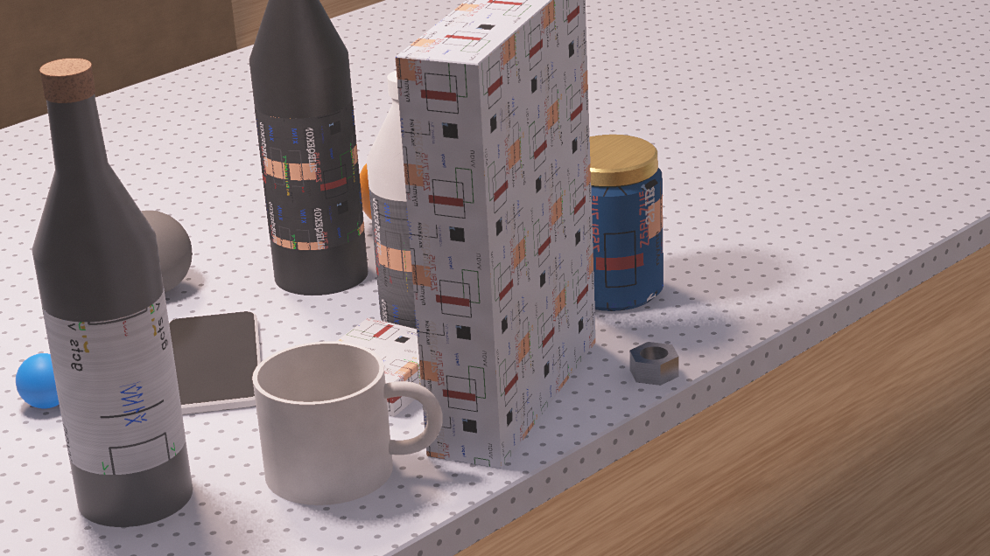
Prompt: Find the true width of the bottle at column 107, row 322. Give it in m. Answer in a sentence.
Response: The physical width of the bottle at column 107, row 322 comes out to 0.07 metres.

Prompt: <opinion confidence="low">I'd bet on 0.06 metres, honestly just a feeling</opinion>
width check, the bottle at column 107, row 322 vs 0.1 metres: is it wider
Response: no

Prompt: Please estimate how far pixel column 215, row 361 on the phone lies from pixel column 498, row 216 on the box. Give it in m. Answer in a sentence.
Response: The Euclidean distance from pixel column 215, row 361 on the phone to pixel column 498, row 216 on the box measures 0.31 metres.

